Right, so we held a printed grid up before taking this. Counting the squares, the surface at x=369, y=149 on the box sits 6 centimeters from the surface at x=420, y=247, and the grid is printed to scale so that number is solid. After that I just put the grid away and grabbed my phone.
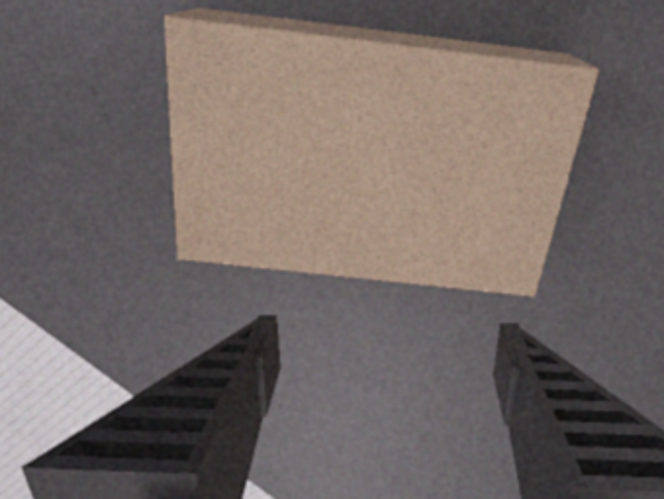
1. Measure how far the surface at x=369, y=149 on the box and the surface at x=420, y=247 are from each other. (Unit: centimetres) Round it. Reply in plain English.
From what you told me, 6 centimeters.
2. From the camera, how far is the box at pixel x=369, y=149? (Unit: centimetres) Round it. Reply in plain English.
25 centimeters.
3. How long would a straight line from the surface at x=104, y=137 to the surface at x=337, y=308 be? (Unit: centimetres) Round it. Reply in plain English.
I get 18 centimeters.
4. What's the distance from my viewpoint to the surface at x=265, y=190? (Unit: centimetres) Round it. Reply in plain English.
Depth: 27 centimeters.
